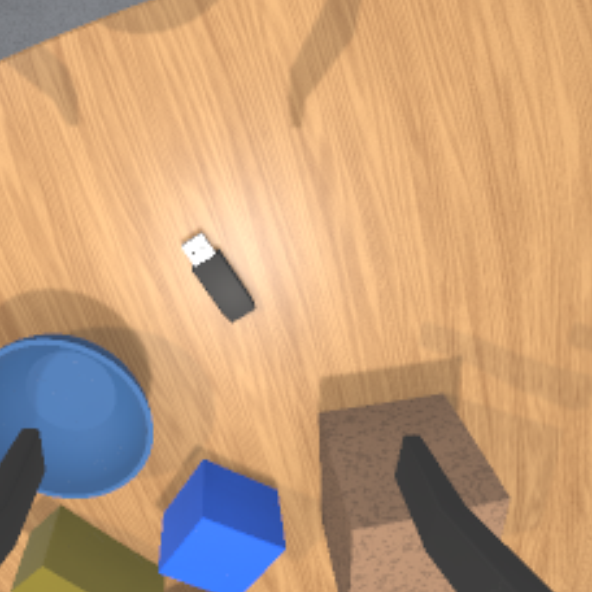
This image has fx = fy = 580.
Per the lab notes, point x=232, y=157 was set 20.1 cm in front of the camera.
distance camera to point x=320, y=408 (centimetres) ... 24.5
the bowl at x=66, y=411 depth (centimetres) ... 22.6
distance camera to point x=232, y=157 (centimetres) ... 20.1
